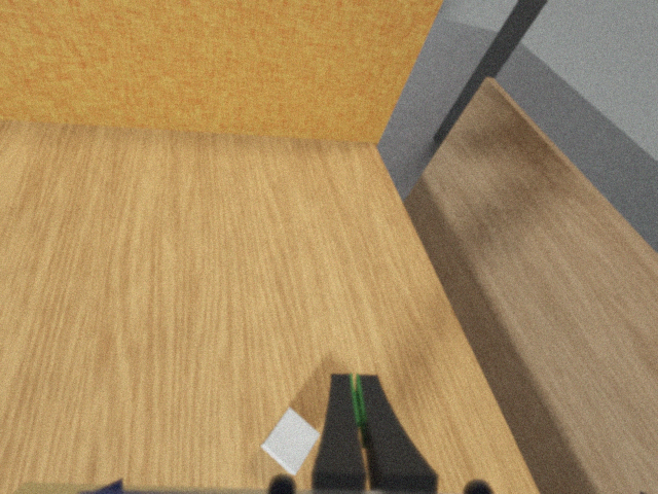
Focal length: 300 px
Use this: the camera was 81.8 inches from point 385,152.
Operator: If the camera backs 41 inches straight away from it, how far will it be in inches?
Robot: That would be 122.8 inches.
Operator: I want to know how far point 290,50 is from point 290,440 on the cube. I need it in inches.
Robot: 21.9 inches
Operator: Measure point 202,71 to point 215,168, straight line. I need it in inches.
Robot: 6.1 inches
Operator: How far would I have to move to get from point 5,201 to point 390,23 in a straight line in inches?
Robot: I get 24.9 inches.
